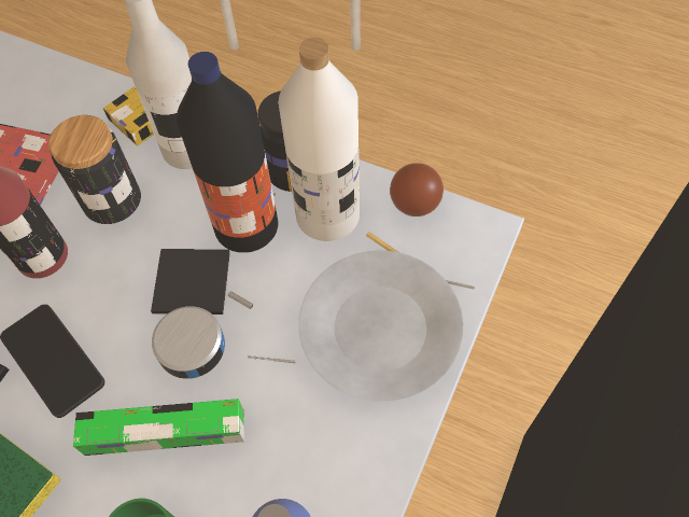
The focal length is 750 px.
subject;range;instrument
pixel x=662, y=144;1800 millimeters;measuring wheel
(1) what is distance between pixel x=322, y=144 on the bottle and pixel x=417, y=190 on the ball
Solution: about 159 millimeters
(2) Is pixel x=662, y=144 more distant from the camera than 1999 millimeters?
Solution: no
